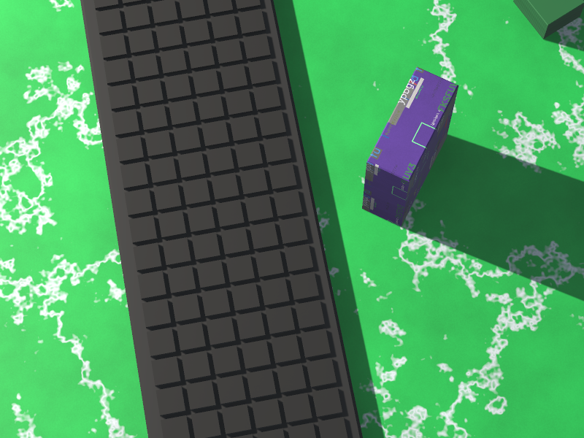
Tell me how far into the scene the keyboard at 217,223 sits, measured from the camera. 36.4 inches
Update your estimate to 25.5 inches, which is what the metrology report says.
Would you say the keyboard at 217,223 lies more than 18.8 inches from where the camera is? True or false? true
